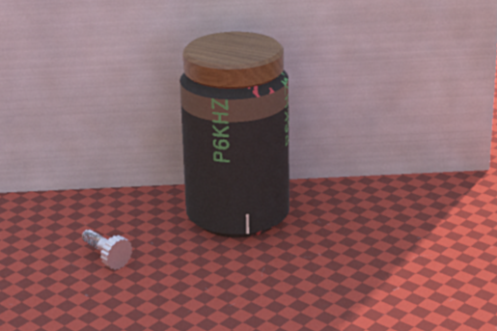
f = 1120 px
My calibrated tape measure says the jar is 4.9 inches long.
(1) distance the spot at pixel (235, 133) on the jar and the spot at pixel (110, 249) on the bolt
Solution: 3.9 inches.
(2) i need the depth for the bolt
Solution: 25.6 inches.
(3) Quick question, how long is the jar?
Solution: 4.9 inches.
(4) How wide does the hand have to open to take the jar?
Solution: 2.5 inches.
